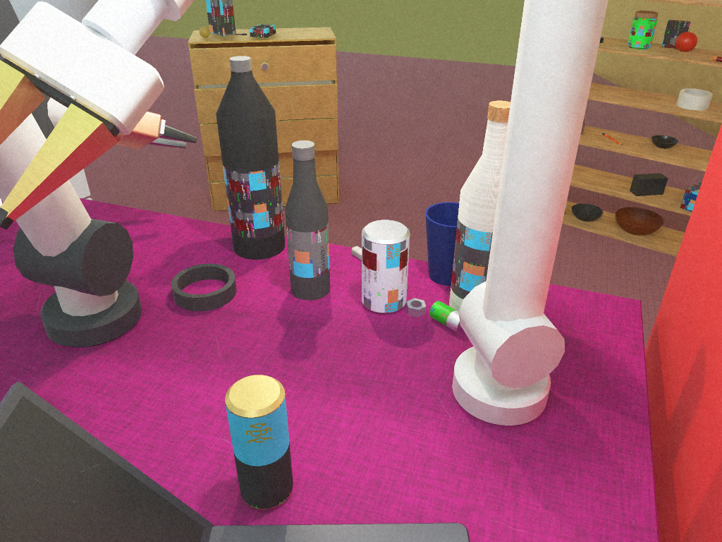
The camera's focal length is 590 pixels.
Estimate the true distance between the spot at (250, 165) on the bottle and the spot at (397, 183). 198.8 cm
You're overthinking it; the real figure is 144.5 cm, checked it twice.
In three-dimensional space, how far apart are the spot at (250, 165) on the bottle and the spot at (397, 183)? 144.5 cm
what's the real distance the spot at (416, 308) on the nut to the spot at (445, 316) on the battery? 3.5 cm
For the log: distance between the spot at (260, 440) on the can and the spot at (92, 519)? 10.3 cm
